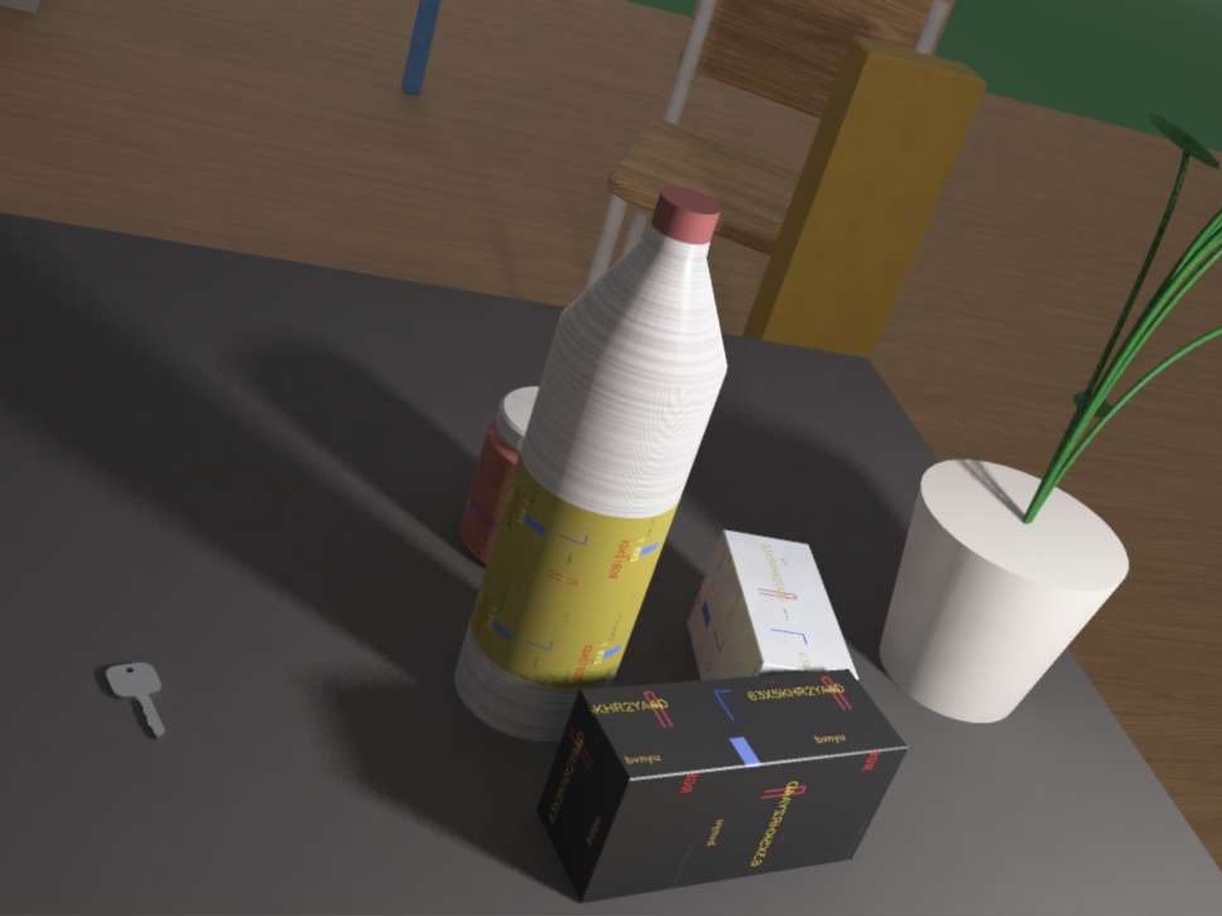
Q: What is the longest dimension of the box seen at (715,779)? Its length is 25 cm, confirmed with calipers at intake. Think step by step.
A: Physical size = 25.0 cm (given)
There's nothing to calculate: the length is 25.0 cm.
